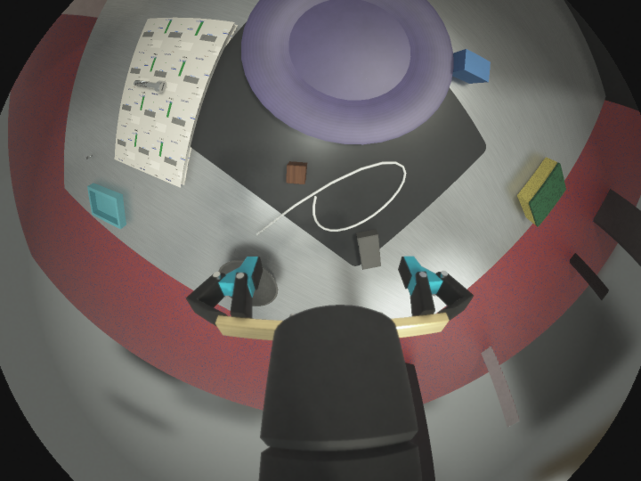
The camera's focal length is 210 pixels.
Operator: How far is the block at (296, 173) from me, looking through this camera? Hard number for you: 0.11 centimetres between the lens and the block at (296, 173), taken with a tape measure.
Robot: That 0.11 centimetres doesn't fit this picture. I'd estimate 21.9 centimetres.
